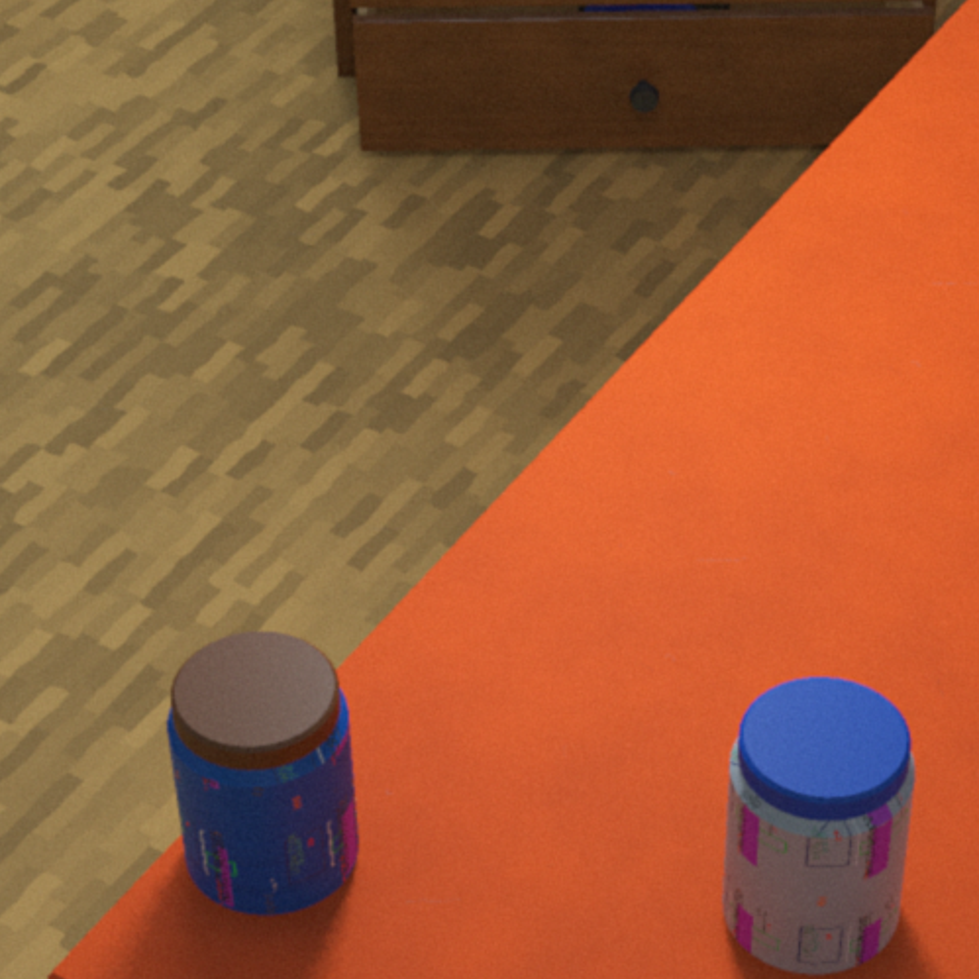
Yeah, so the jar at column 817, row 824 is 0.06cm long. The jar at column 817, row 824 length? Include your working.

0.06cm can't be right, so I'll go by the picture.
Depth ≈ 131.0 cm
Opposite edges: (804, 972), (830, 677)
Size in the image = √((830 − 804)² + (972 − 677)²) = 296 px
Focal length ≈ 3010 px
True size = depth × size in the image ÷ focal length = 131.0 × 296 ÷ 3010 = 12.9 cm
